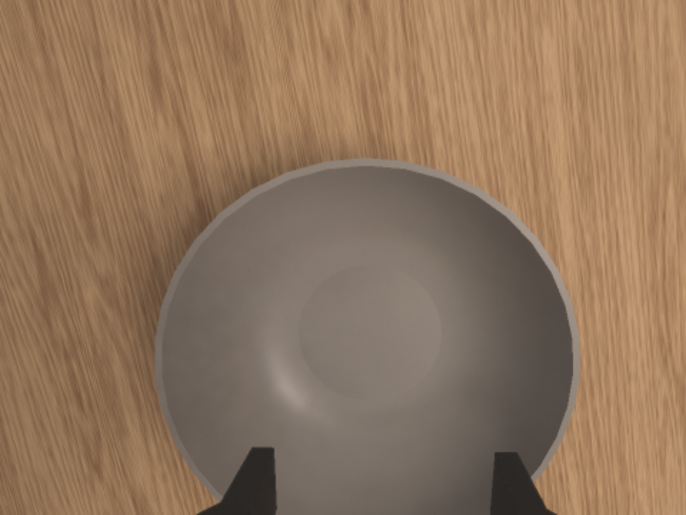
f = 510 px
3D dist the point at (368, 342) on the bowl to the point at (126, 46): 7 in.
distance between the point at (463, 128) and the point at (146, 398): 9 in.
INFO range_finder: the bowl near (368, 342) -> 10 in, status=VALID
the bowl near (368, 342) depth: 10 in.
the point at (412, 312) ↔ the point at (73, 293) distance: 7 in.
